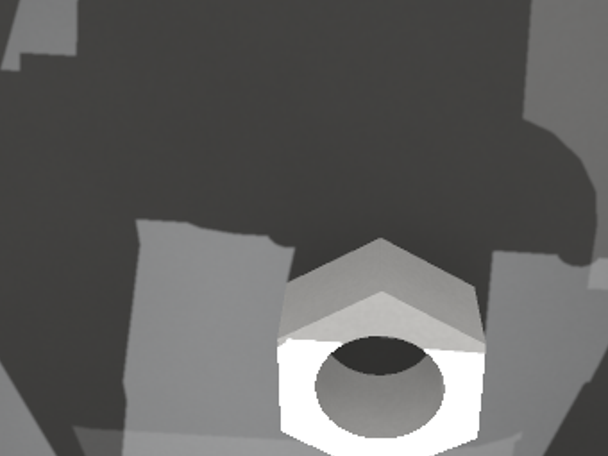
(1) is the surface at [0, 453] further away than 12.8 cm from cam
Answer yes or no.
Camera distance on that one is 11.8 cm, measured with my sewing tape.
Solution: No.
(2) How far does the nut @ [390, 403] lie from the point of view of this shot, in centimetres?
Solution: 10.2 cm.
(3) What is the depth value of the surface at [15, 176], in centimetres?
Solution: 9.8 cm.
